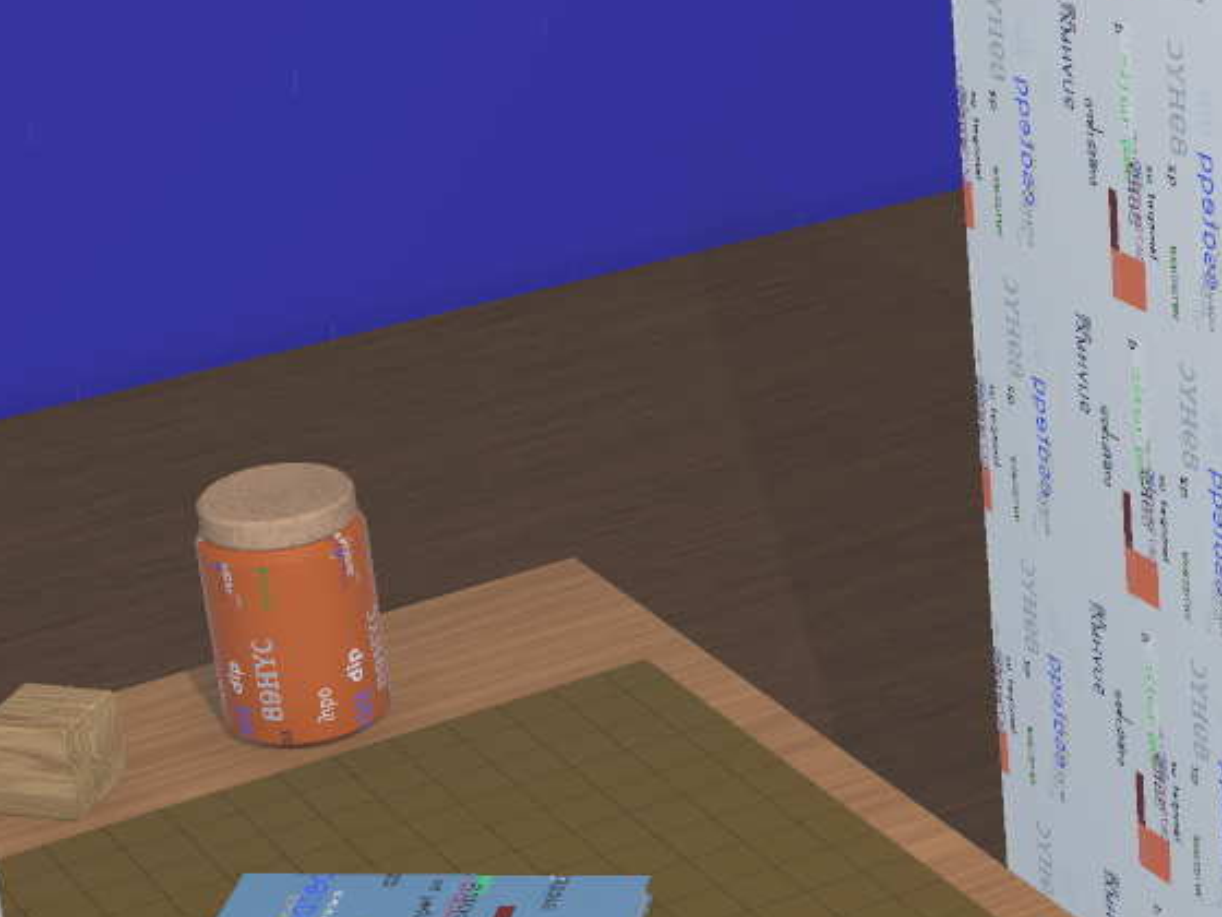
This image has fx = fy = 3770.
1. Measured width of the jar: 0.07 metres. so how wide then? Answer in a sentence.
It's 0.07 metres.
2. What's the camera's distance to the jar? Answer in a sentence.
That's 1.56 metres.
